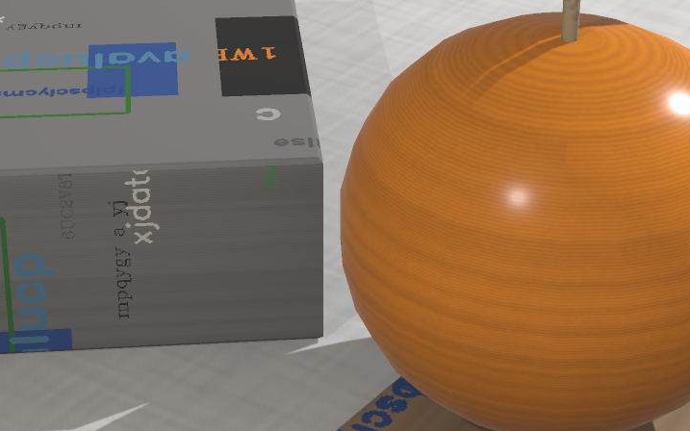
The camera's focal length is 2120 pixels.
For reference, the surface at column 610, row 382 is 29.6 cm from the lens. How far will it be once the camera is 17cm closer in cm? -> 12.6
